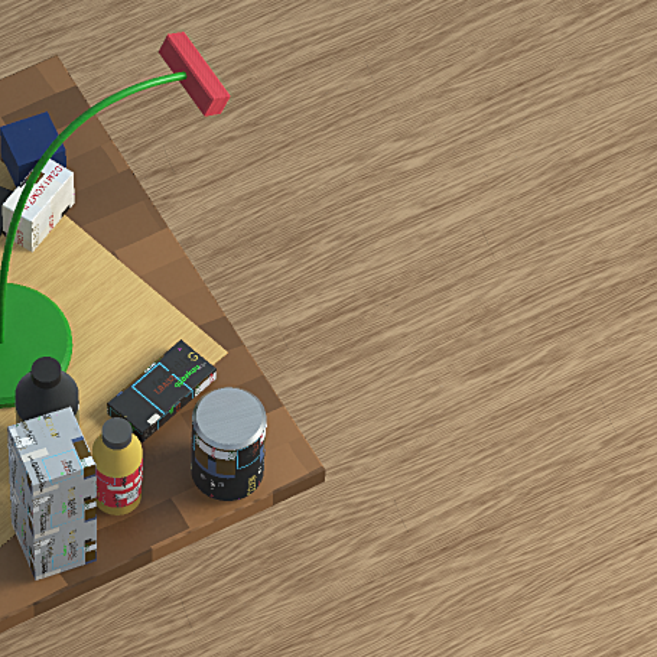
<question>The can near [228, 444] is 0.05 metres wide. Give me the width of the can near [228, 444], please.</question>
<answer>0.05 metres.</answer>
